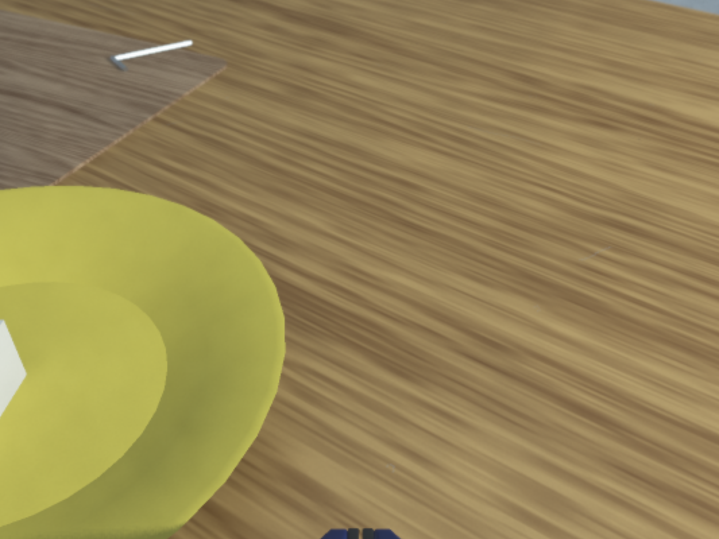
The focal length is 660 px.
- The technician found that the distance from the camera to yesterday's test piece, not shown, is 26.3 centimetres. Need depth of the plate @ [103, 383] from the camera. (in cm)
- Approx. 20.9 centimeters
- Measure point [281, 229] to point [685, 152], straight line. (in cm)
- Approx. 22.3 centimeters
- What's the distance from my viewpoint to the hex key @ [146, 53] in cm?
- Approx. 41.4 centimeters
